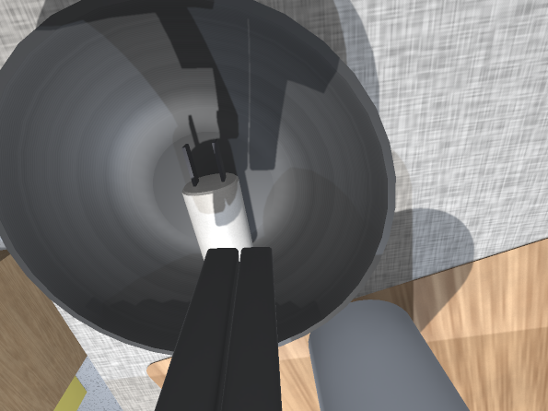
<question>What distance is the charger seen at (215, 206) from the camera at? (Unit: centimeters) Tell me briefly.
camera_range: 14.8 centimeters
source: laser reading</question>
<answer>No need to estimate: it's 14.8 centimeters.</answer>
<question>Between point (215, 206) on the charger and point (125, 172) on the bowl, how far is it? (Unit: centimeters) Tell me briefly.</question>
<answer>Straight line: 6.8 centimeters.</answer>
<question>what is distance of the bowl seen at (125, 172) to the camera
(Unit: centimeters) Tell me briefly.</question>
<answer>16.8 centimeters from the camera.</answer>
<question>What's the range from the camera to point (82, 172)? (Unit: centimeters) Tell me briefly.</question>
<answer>The camera is 15.3 centimeters from point (82, 172).</answer>
